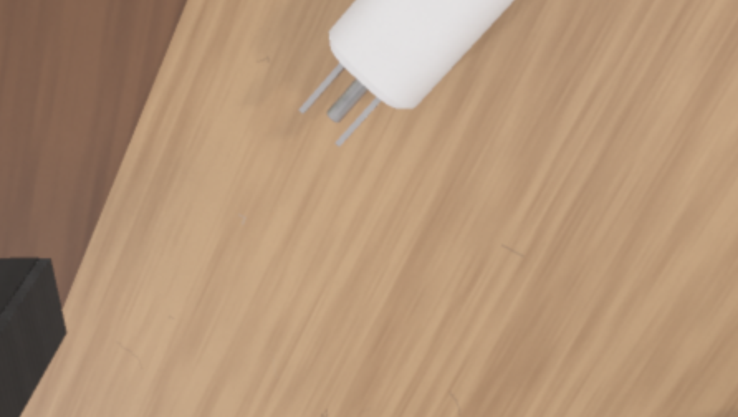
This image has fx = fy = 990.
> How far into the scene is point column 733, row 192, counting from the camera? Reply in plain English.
I'd say 10.4in.
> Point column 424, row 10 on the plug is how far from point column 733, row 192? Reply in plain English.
approx 3.9in
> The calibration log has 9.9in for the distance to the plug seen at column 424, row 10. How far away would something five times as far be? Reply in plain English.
That would be 49.5in.
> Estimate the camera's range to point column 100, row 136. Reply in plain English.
That's 12.7in.
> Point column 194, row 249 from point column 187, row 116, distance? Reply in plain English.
It comes to 1.7in.
